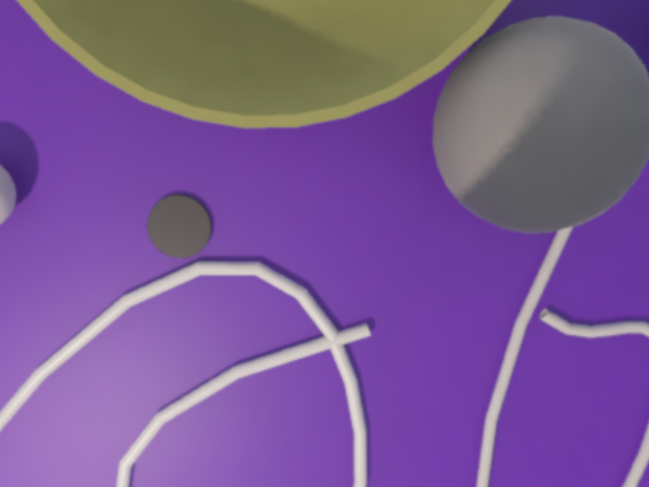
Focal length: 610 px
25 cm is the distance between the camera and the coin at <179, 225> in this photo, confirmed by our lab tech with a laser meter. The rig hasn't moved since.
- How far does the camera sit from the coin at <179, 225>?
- 25 cm.
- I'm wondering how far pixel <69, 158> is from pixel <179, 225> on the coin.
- Approximately 5 cm.
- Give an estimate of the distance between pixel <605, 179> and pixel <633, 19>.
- Approximately 9 cm.
